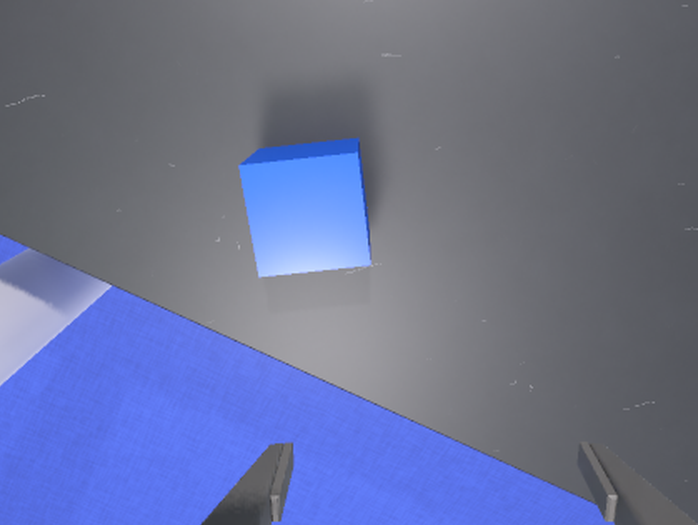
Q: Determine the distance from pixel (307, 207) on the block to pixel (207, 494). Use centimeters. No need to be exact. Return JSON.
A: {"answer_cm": 126}
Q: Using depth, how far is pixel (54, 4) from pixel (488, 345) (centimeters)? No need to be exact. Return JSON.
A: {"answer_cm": 31}
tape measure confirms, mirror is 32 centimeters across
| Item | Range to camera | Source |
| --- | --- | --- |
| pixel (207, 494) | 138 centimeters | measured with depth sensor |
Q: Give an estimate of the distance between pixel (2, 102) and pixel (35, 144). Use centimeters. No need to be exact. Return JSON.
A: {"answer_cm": 3}
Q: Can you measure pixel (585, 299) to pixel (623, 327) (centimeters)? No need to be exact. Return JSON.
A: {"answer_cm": 3}
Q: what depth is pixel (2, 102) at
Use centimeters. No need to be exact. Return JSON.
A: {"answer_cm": 34}
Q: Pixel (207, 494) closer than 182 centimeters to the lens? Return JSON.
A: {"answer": true}
